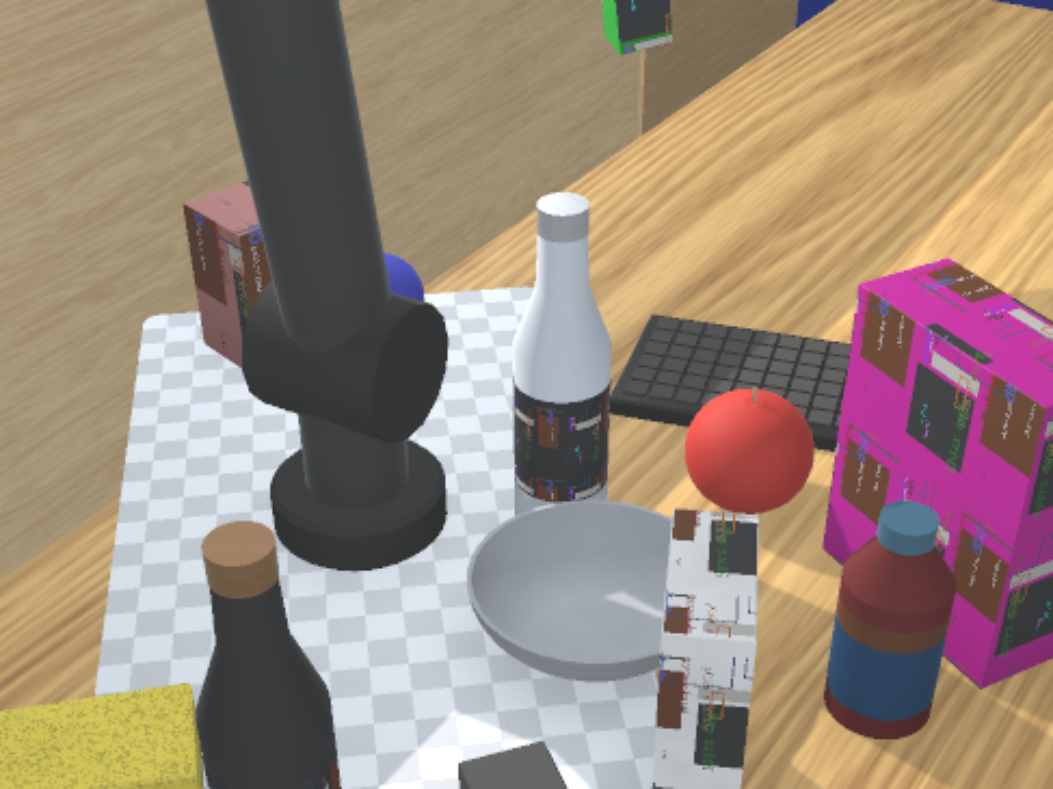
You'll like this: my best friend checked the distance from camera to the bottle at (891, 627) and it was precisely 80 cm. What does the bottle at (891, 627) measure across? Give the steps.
Depth = 80.0 cm (your figure)
Edges: (838, 611), (947, 628)
Apparent size = √((947 - 838)² + (628 - 611)²) = 110 px
Focal length ≈ 1520 px
True size = depth · apparent size / focal length = 80.0 · 110 / 1520 = 5.8 cm
